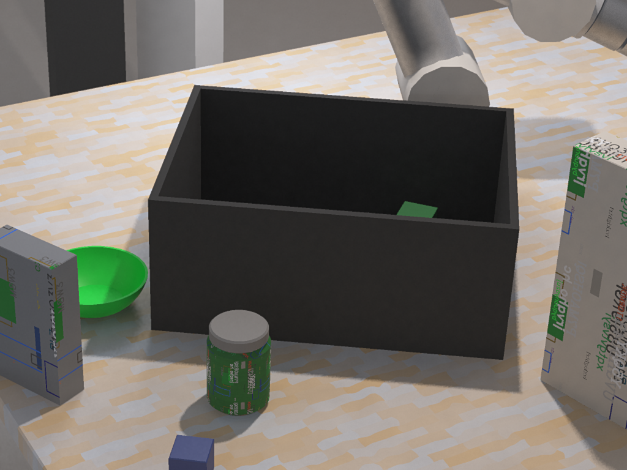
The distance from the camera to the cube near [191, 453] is 4.7 feet.
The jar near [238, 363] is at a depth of 4.9 feet.
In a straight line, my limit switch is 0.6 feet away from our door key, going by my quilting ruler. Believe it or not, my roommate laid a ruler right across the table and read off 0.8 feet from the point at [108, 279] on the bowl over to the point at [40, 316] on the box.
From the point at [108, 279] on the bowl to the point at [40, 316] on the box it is 0.8 feet.
